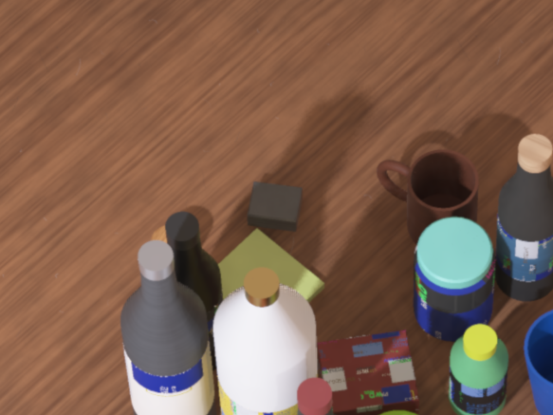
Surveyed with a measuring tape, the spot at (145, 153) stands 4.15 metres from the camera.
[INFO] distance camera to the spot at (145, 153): 4.15 metres
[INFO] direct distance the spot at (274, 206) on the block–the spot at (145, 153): 0.19 metres
